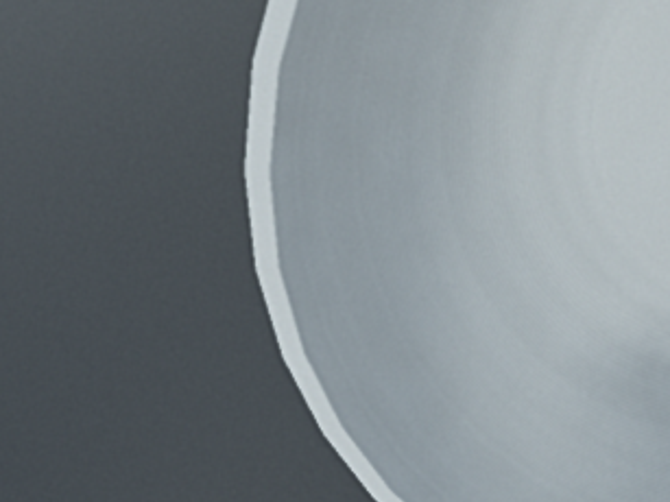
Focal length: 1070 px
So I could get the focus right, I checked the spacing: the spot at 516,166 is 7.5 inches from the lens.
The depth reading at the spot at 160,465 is 9.5 inches.
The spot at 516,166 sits 7.5 inches from the camera.
